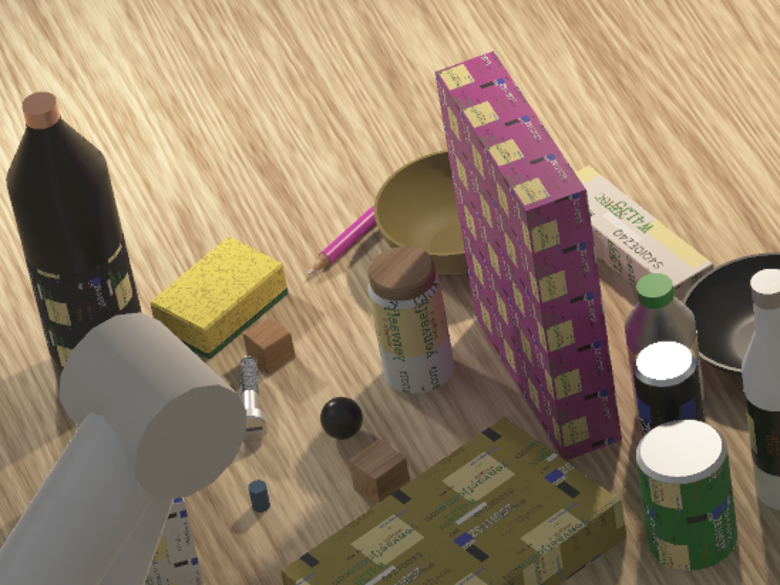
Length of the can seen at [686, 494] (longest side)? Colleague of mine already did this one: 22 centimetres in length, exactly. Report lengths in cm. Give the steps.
Physical span ≈ 22.0 cm, as given
There's nothing to calculate: the length is 22.0 cm.
